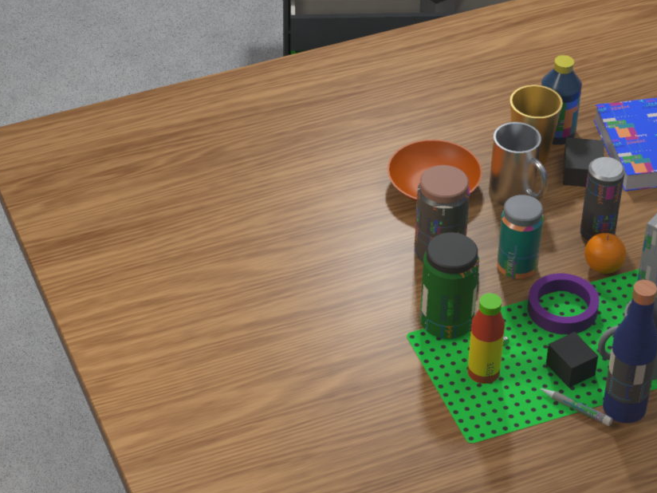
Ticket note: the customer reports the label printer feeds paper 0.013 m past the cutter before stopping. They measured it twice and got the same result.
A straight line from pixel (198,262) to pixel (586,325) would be 0.58 m long.
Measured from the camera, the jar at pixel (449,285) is 2.69 m away.
